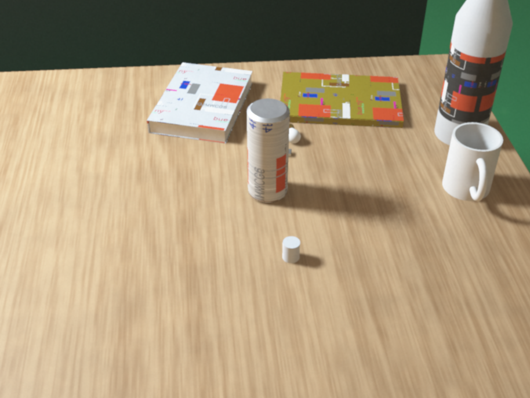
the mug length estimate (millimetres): 105
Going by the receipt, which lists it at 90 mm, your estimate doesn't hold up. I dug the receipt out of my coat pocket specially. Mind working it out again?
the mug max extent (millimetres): 90
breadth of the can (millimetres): 44
